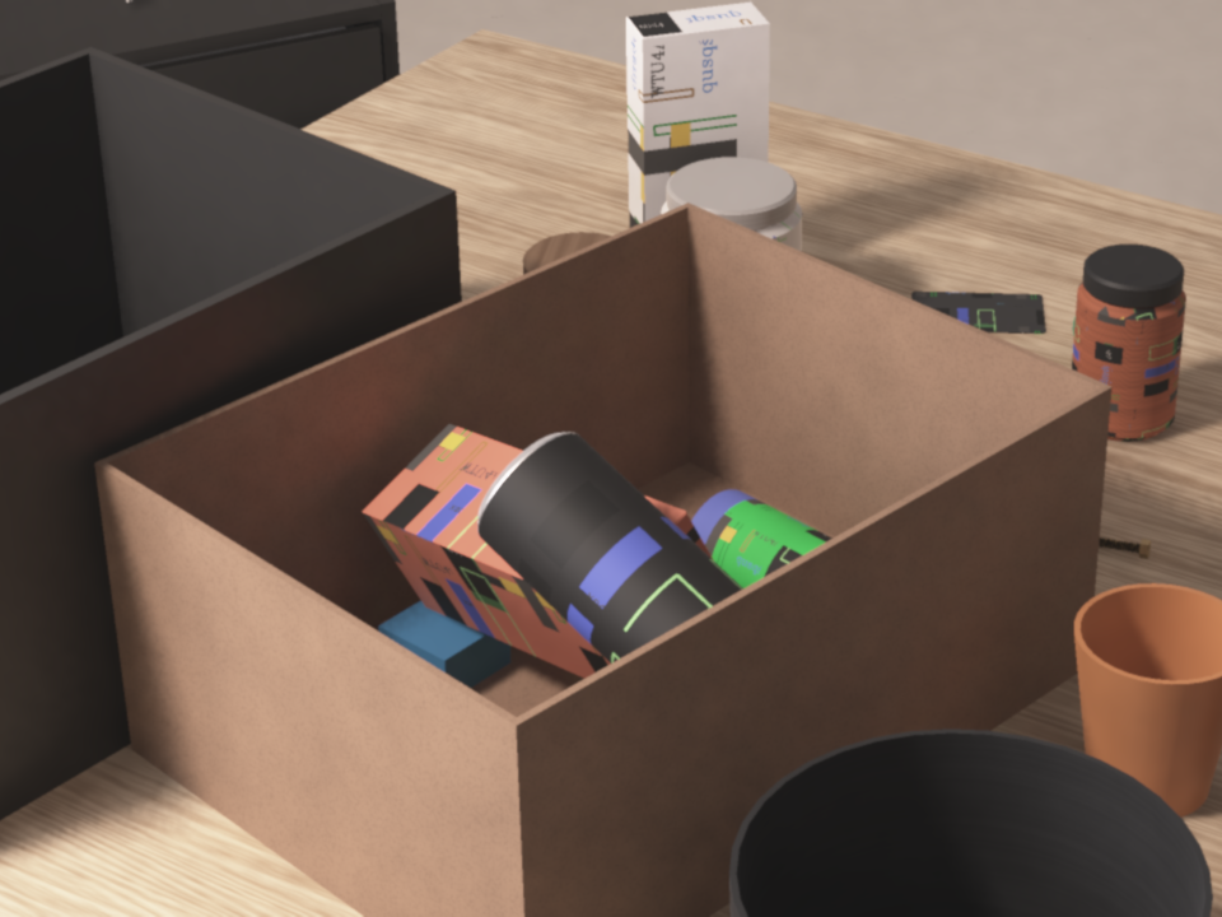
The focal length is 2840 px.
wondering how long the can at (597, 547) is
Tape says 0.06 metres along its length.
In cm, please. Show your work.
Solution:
True size = 6.0 cm (given)
Answer: 6.0 cm
